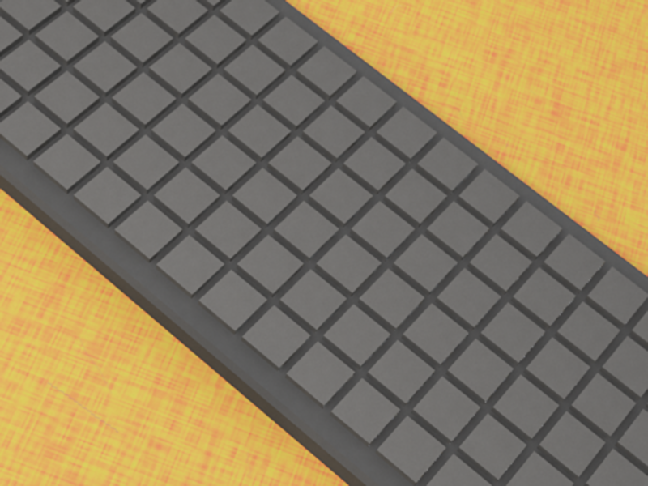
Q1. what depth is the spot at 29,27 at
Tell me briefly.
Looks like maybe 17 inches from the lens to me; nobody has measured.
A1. The spot at 29,27 is at a depth of 19.3 inches.

